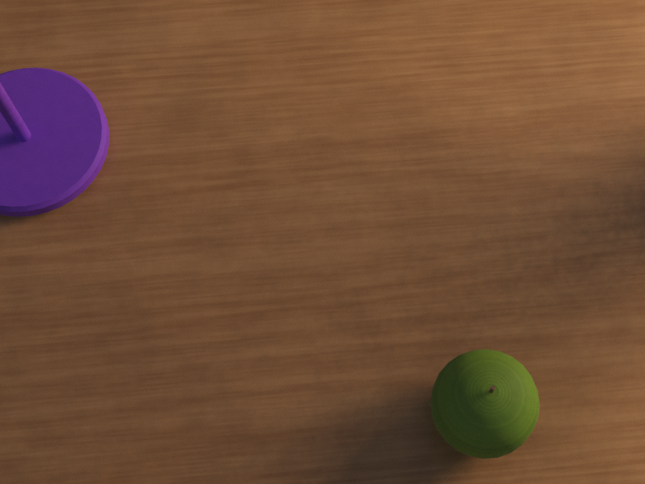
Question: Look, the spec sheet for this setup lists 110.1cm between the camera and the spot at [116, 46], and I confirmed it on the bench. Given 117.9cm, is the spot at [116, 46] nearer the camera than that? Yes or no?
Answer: yes

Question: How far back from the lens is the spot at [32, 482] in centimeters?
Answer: 93.2

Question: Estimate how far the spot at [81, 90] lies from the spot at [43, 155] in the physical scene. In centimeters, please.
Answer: 8

